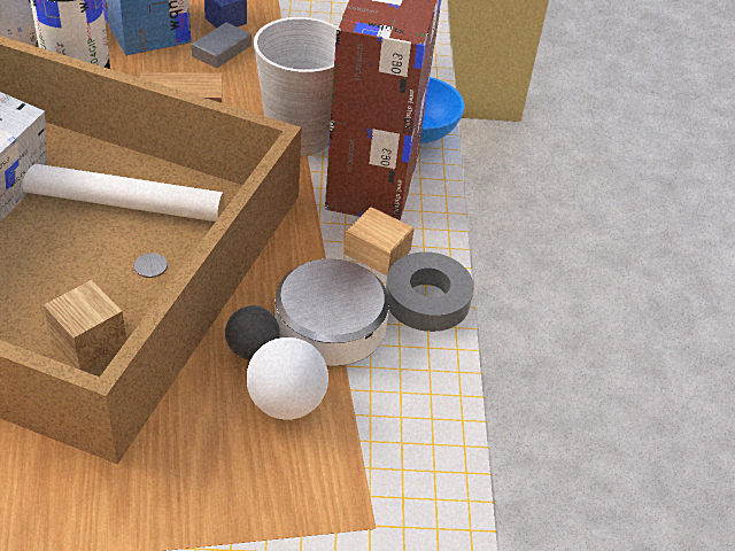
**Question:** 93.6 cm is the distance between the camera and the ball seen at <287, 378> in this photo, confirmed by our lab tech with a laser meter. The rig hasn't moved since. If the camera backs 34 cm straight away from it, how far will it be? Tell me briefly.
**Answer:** Going by the figure you gave, it's 127.6 cm.

